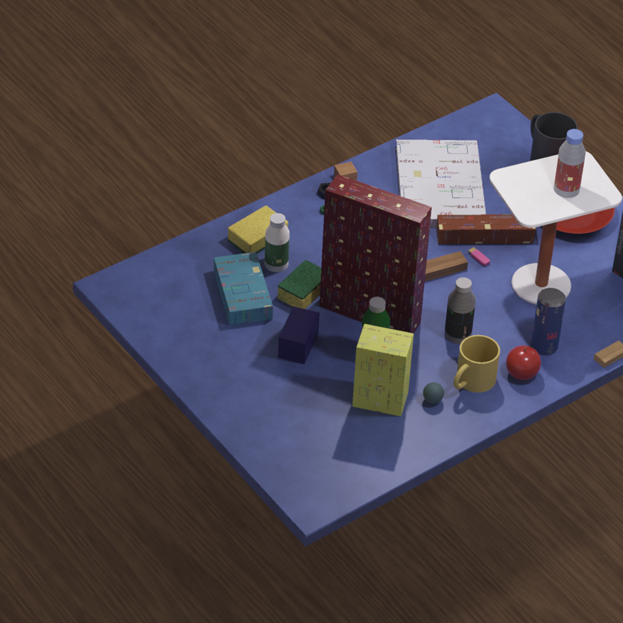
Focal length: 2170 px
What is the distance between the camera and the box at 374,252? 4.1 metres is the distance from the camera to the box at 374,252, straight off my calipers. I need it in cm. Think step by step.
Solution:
Depth = 410.0 cm (given)
Answer: 410.0 cm
